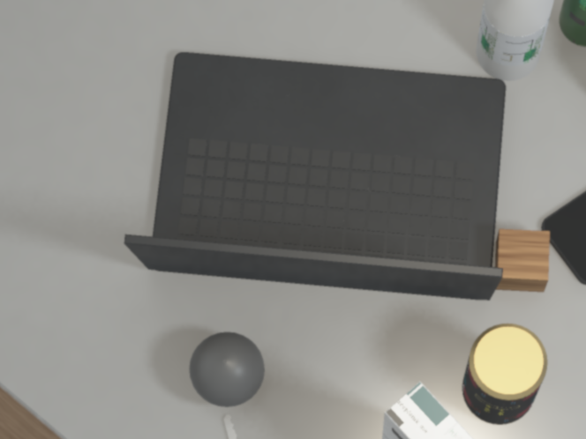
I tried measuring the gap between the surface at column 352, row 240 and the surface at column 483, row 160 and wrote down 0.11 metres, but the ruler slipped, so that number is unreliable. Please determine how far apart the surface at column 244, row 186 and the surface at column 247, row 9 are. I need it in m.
Somewhere around 0.18 metres.
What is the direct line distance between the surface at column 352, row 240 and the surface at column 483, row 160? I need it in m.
0.14 metres
